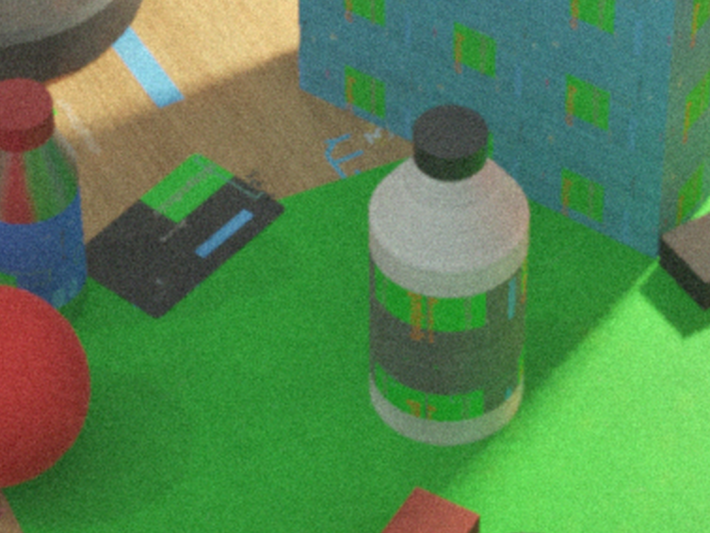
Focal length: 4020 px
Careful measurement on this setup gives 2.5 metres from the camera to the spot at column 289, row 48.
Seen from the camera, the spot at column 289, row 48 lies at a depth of 2.5 metres.
